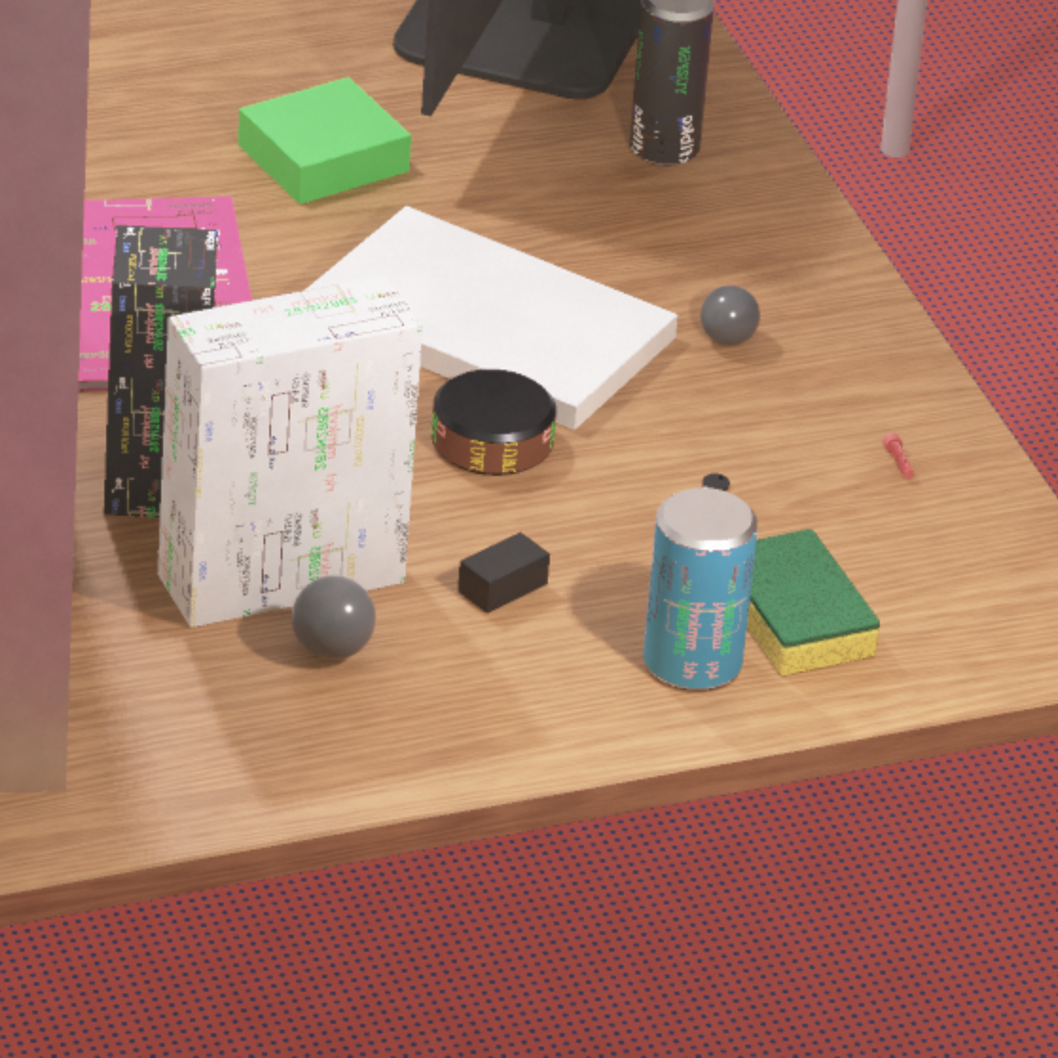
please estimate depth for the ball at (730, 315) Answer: The ball at (730, 315) has a depth from the camera of 431 cm.
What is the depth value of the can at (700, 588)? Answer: Seen from the camera, the can at (700, 588) lies at a depth of 396 cm.
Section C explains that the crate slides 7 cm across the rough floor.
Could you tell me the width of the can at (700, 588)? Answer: Width-wise, the can at (700, 588) comes in at 6 cm.
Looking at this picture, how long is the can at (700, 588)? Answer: The longest visible dimension of the can at (700, 588) is 13 cm.
